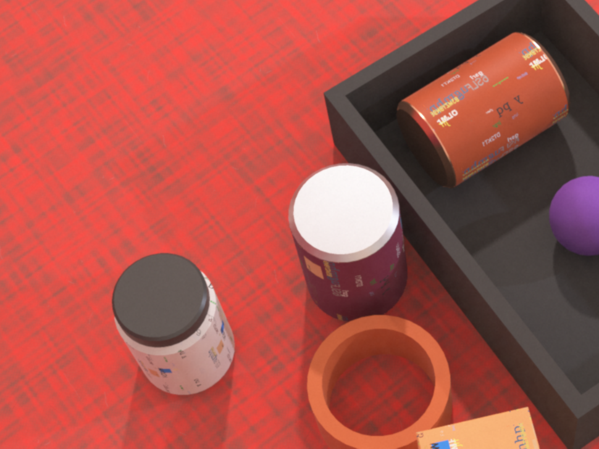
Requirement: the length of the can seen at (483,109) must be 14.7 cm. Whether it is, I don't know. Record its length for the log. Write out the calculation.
Depth ≈ 102.7 cm
Edges: (412, 153), (555, 63)
Span in the image = sqrt((555 - 412)^2 + (153 - 63)^2) = 169 px
Focal length ≈ 1400 px
Actual span = depth * span in the image / focal length = 102.7 * 169 / 1400 = 12.4 cm
